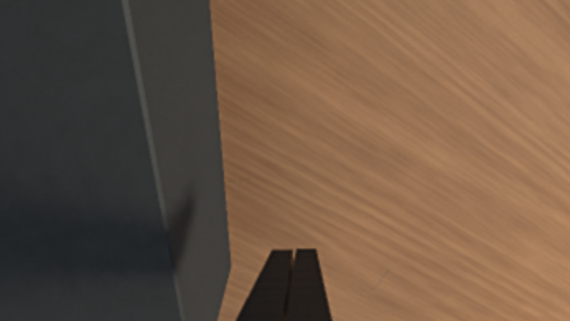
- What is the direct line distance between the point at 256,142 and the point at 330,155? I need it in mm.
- 30 mm
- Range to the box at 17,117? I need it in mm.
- 100 mm
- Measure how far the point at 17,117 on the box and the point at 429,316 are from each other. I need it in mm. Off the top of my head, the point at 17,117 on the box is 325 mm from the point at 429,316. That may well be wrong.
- 203 mm
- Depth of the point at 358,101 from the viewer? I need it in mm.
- 155 mm
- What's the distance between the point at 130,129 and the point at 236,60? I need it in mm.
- 62 mm
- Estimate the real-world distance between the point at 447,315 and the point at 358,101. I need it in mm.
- 136 mm
